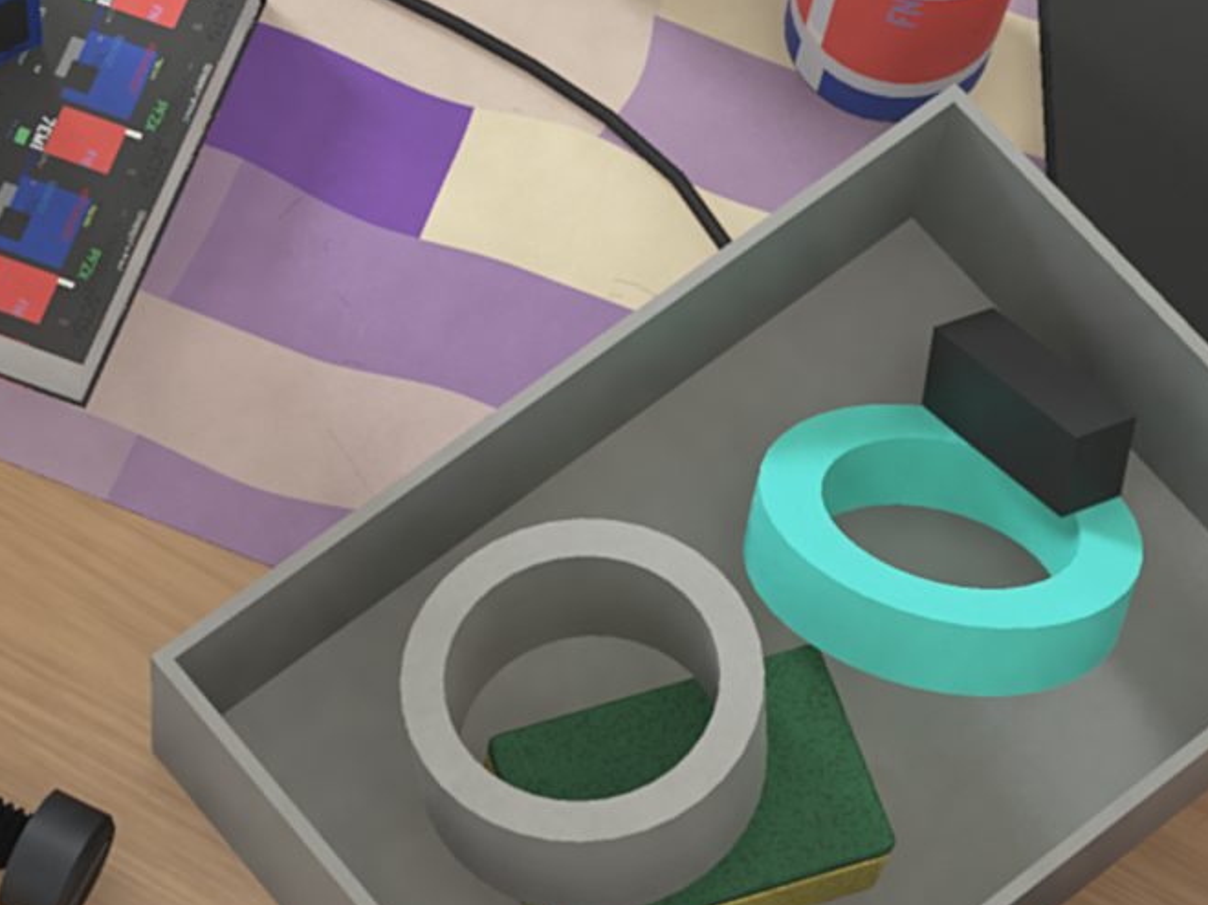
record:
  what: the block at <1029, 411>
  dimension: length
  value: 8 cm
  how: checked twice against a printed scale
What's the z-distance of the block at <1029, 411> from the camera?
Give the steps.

True span = 8.0 cm (from the question)
Edges: (931, 339), (1122, 485)
Span in the image = √((1122 - 931)² + (485 - 339)²) = 240 px
Focal length ≈ 3960 px
Distance from the camera = focal length · true span / span in the image = 3960 · 8.0 / 240 = 132.0 cm
